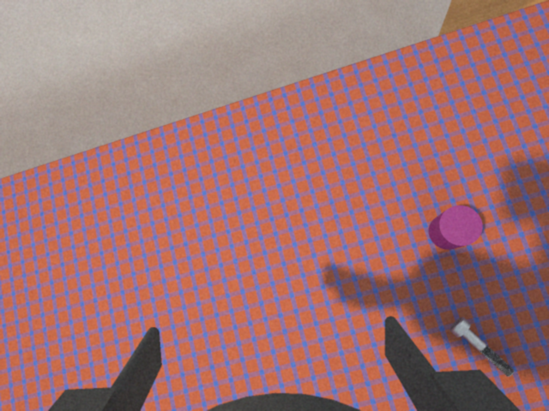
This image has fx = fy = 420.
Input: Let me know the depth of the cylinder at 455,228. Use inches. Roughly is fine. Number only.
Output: 12
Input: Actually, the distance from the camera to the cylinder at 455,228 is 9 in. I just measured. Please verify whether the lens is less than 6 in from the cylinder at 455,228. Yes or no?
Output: No
